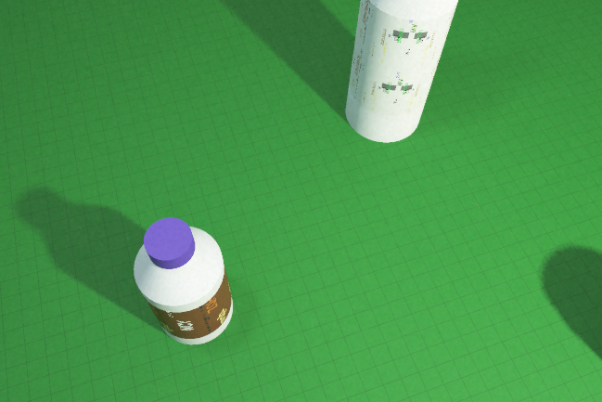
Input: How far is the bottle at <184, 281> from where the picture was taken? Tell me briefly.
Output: The z-distance from the camera to the bottle at <184, 281> is 35.1 centimeters.
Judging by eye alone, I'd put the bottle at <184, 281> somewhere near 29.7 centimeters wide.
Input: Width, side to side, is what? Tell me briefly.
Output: The width across the bottle at <184, 281> works out to 5.6 centimeters.
